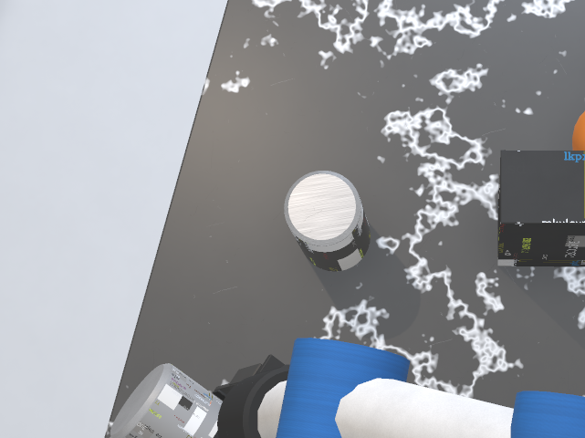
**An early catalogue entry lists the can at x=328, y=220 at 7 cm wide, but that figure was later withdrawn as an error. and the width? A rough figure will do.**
I'd put it at 6 cm.

